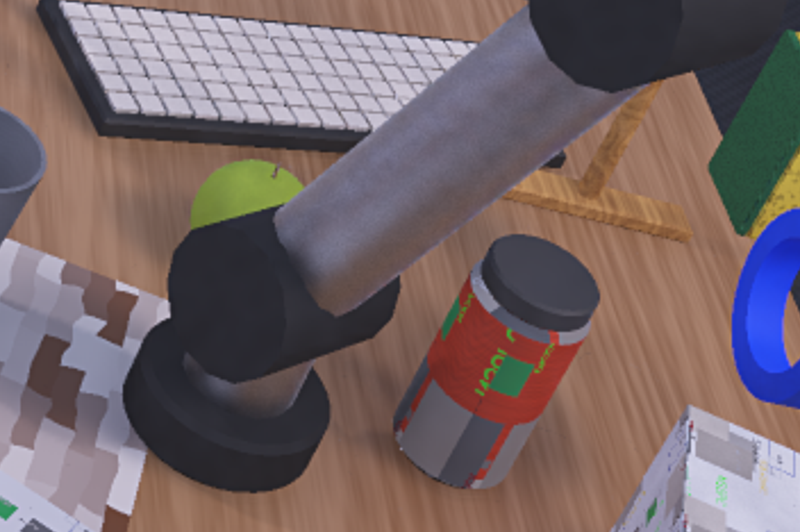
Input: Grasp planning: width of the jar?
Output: Approximately 0.2 ft
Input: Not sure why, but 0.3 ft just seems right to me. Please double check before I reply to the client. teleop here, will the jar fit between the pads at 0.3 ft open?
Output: Yes
